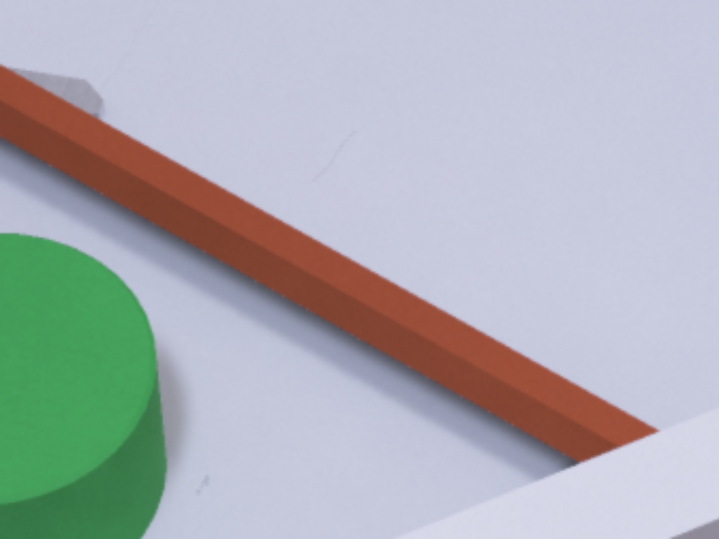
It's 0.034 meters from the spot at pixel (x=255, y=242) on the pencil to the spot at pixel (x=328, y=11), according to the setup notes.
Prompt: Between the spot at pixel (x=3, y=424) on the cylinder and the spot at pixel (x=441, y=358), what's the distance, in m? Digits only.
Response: 0.039

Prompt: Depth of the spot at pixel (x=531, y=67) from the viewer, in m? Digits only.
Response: 0.44

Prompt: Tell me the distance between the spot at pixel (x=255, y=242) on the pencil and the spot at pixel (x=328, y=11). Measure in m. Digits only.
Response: 0.034

